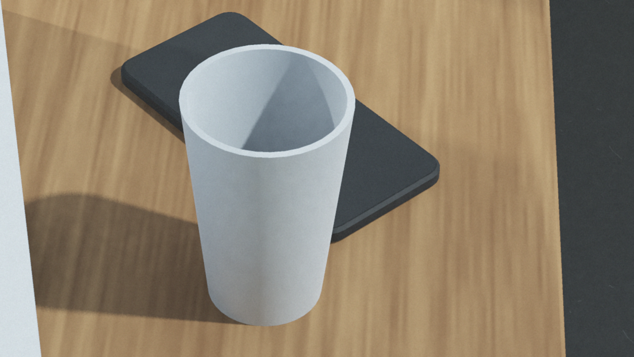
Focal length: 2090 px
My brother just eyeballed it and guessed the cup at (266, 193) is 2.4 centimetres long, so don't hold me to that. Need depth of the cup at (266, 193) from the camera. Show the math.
True span ≈ 11.6 cm
Edges: (258, 44), (300, 316)
Span in the image = √((300 − 258)² + (316 − 44)²) = 275 px
Distance = focal length × true span ÷ span in the image = 2090 × 11.6 ÷ 275 = 88.2 cm
